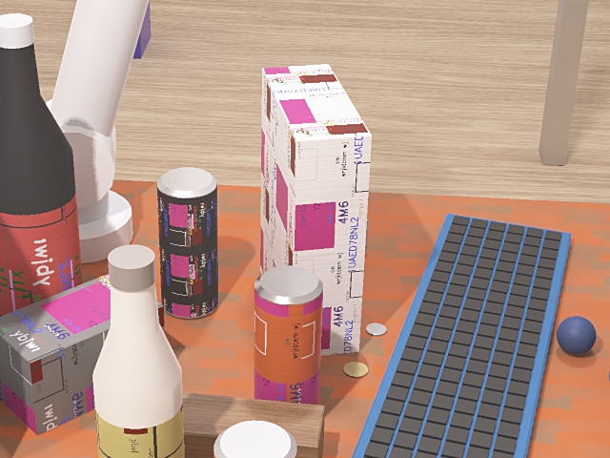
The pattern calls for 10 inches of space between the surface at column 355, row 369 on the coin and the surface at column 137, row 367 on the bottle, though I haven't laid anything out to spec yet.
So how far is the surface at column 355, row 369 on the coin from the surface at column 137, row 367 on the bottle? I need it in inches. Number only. 12.2
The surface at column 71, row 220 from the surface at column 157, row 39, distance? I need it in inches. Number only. 122
